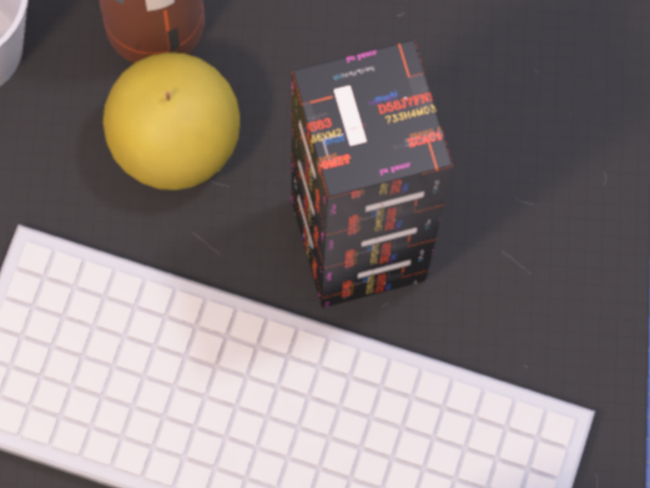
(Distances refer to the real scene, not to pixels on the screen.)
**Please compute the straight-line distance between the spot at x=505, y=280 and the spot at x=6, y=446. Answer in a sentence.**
The distance from the spot at x=505, y=280 to the spot at x=6, y=446 is 0.31 m.

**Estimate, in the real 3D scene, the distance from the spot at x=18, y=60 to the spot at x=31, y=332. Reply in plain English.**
Straight-line distance, the spot at x=18, y=60 to the spot at x=31, y=332: 0.17 m.

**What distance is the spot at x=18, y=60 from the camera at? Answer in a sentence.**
Measured from the camera, the spot at x=18, y=60 is 1.28 m away.

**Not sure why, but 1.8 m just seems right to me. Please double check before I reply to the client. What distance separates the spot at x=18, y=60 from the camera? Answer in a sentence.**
The scene depth at the spot at x=18, y=60 is 1.28 m.

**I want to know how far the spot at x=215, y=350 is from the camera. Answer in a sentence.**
Relative to the camera, the spot at x=215, y=350 sits at a depth of 1.23 m.

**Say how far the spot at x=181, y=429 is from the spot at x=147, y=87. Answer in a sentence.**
From the spot at x=181, y=429 to the spot at x=147, y=87 it is 0.2 m.

